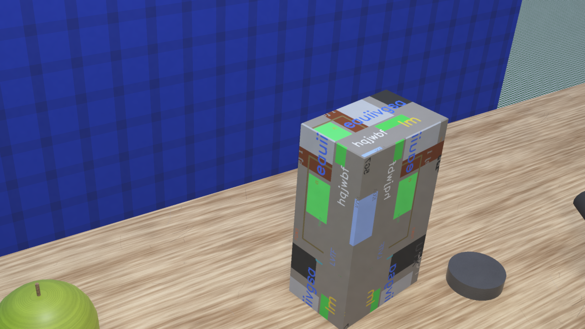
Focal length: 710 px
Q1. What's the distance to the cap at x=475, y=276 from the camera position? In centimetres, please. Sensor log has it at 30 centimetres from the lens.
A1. 30 centimetres

